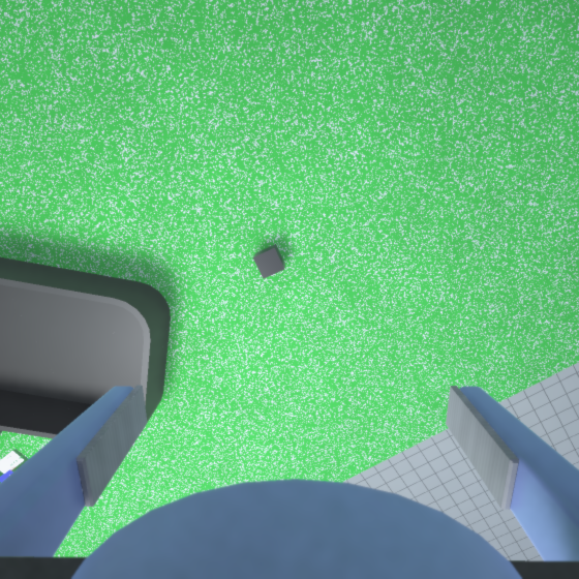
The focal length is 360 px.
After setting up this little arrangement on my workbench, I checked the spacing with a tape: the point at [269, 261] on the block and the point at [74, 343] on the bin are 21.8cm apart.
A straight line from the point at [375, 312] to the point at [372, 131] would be 16.3cm long.
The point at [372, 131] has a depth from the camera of 30.2cm.
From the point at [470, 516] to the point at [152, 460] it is 107.1cm.
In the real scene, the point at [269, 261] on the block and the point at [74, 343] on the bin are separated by 21.8cm, point to point.
